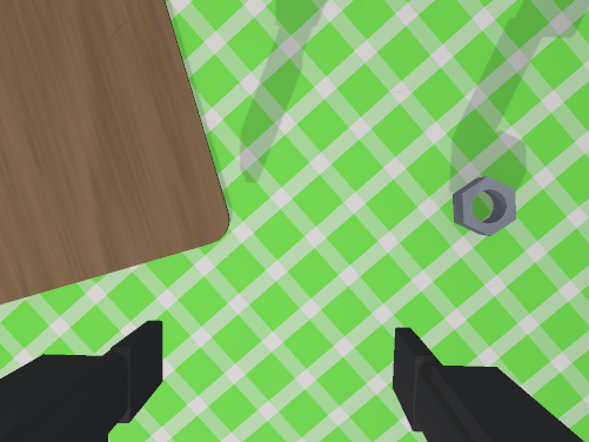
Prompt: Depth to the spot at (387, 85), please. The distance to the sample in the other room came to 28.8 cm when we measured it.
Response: about 20.1 cm

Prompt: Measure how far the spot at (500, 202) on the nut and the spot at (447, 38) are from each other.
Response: about 8.8 cm

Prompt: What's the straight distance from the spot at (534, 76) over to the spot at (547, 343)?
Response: about 14 cm

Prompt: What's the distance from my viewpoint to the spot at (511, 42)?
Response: about 19.8 cm

